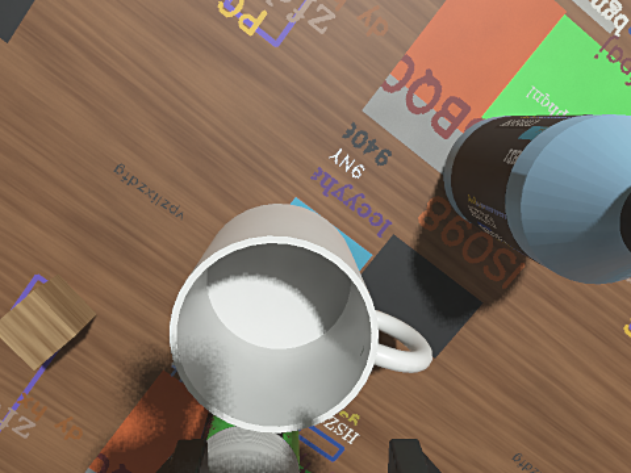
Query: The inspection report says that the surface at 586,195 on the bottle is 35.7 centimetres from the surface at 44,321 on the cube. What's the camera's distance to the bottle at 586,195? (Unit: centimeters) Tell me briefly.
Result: 26 centimetres from the camera.
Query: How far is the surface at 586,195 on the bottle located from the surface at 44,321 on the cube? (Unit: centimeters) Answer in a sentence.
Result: The stated value is 35.7 centimetres.
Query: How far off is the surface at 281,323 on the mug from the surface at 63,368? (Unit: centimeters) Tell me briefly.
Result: 18.3 centimetres
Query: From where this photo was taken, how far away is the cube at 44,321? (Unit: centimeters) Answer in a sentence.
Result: The depth is 40 centimetres.
